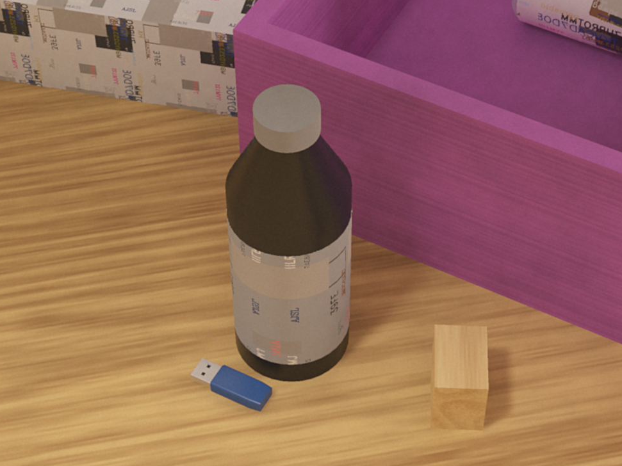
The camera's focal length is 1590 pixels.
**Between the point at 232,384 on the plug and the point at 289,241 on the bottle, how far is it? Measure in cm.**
10.7 cm

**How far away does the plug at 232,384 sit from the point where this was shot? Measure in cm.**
79.7 cm

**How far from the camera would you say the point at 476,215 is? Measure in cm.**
80.8 cm

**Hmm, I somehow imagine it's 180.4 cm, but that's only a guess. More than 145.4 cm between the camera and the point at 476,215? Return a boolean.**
false

